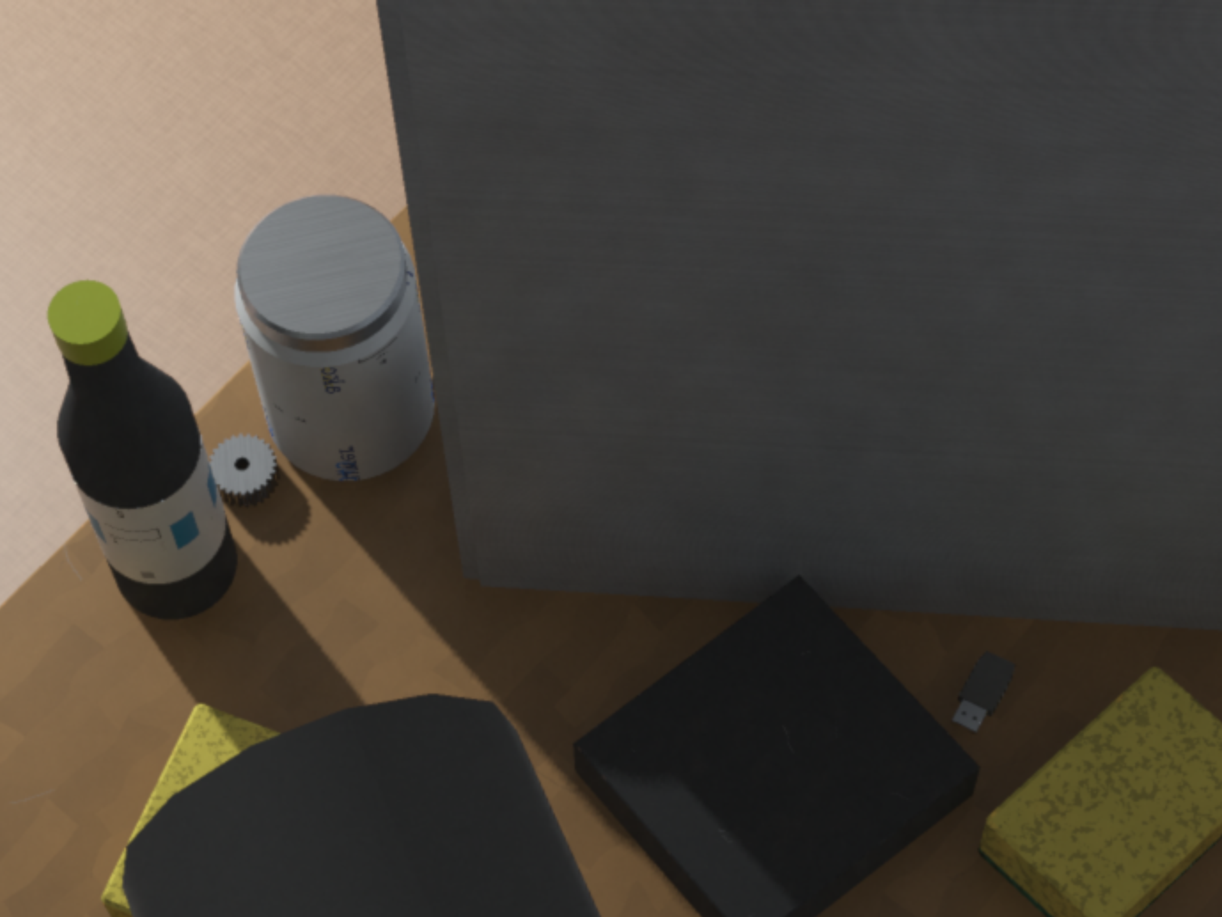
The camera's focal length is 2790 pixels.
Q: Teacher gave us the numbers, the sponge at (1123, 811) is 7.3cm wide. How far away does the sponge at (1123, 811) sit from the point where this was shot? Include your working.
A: Real span ≈ 7.3 cm (given)
Edge pixels: (1066, 747), (1184, 873)
Span in pixels = √((1184 − 1066)² + (873 − 747)²) = 173 px
Depth = focal length × real span / span in pixels = 2790 × 7.3 / 173 = 117.7 cm
